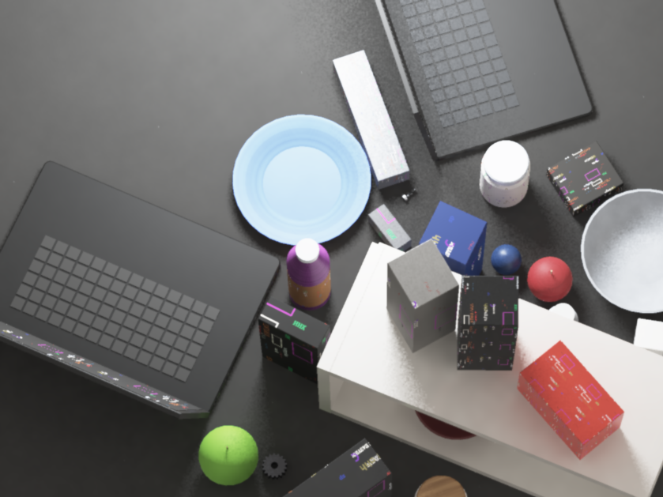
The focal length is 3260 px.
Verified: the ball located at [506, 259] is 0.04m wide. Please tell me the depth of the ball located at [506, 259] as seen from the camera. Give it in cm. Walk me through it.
Real size = 4.0 cm (given)
Opposite edges: (495, 249), (516, 269)
Apparent size = √((516 − 495)² + (269 − 249)²) = 29 px
Depth = focal length × real size / apparent size = 3260 × 4.0 / 29 = 449.7 cm
